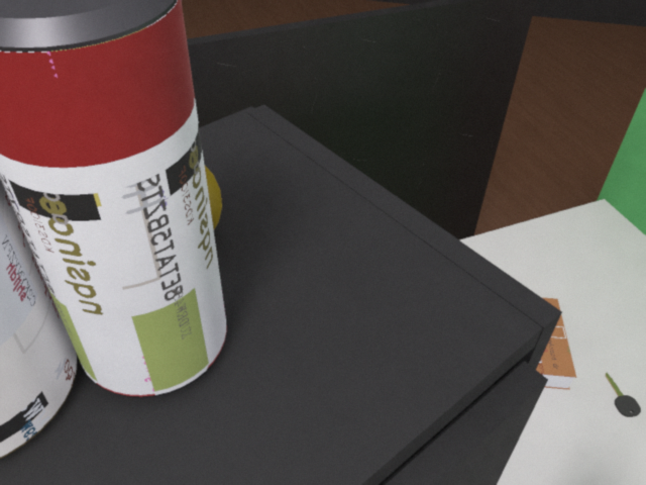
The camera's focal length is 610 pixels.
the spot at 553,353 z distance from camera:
750 millimeters.
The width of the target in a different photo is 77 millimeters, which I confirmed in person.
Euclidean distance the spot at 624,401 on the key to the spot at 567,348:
87 millimeters.
